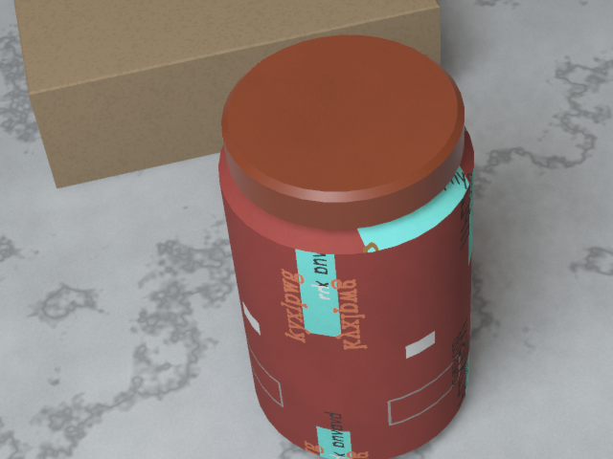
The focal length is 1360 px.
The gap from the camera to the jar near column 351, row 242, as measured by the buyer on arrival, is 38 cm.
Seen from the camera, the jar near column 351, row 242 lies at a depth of 38 cm.
